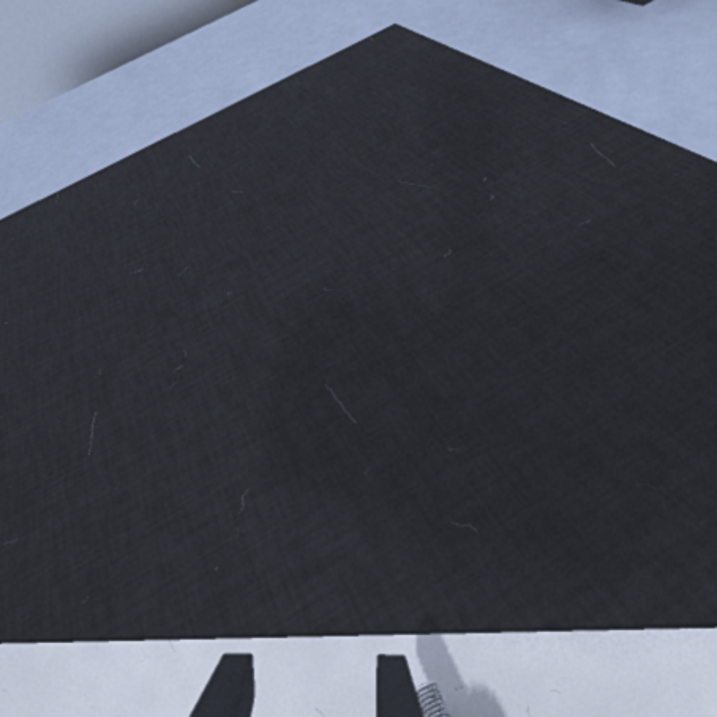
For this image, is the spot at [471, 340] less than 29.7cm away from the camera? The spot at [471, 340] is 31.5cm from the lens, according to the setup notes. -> no
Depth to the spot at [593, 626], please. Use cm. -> approx. 20.9cm
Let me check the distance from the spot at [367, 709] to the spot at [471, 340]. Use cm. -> approx. 17.5cm
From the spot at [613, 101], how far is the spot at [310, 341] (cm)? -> approx. 248.3cm
